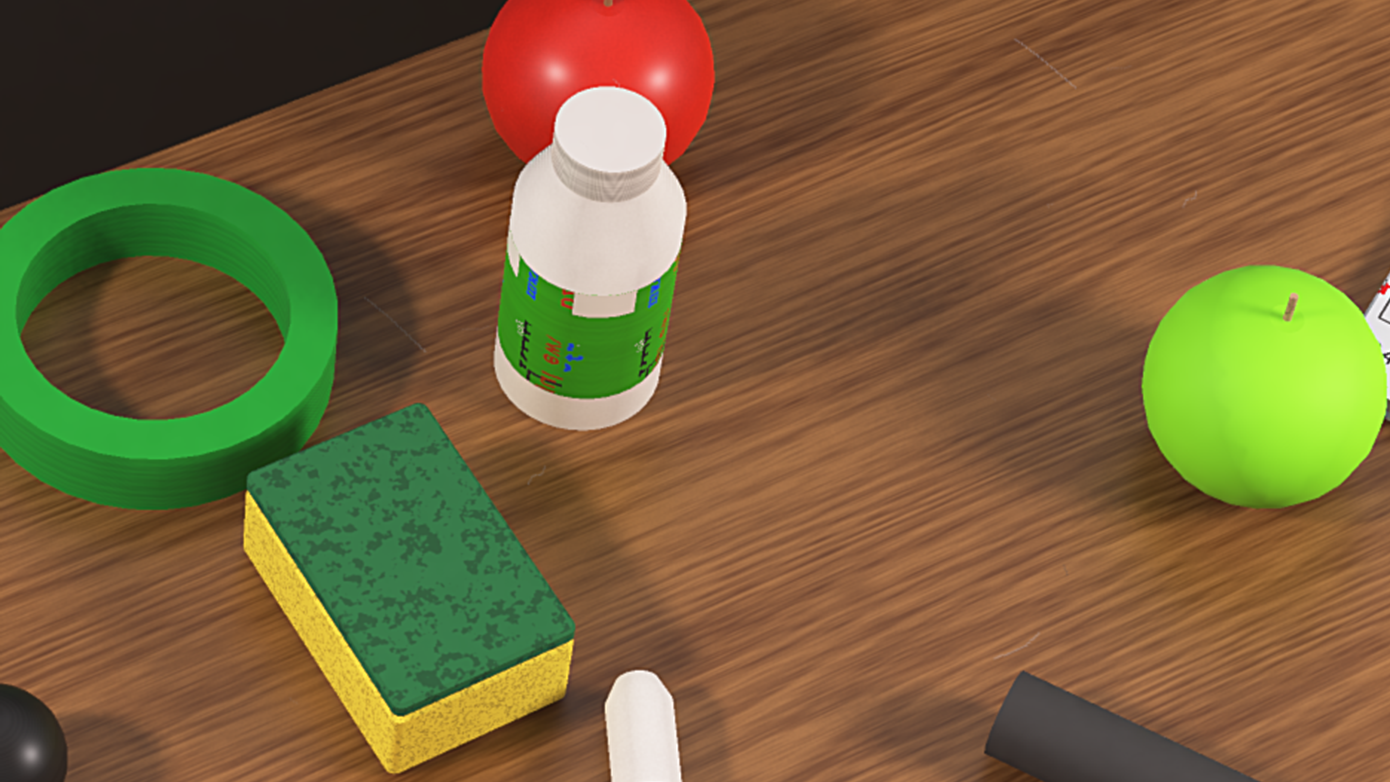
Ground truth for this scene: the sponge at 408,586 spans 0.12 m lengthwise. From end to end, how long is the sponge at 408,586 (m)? 0.12 m
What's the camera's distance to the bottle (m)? 1.71 m
